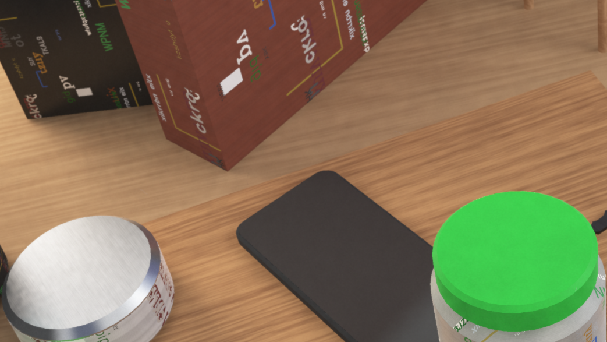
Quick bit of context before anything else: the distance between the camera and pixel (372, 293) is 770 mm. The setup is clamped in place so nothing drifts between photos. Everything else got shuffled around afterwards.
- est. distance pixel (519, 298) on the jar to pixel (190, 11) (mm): 357
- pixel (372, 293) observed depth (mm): 770
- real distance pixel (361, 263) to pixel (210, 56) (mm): 193
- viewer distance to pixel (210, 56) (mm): 842
